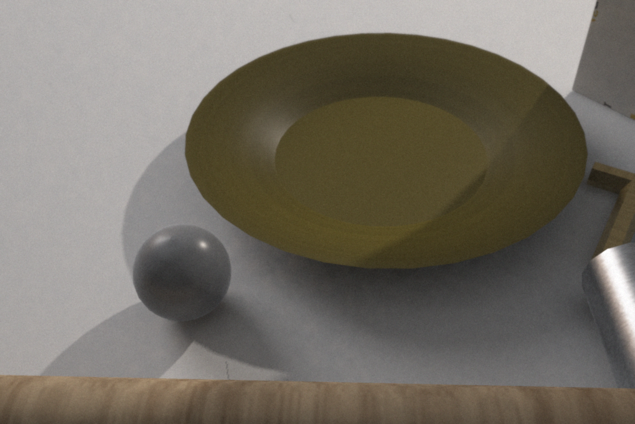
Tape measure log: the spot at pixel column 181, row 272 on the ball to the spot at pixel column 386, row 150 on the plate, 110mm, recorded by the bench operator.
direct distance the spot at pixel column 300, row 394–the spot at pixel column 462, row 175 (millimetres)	124
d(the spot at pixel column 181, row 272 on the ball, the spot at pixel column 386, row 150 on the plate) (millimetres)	110
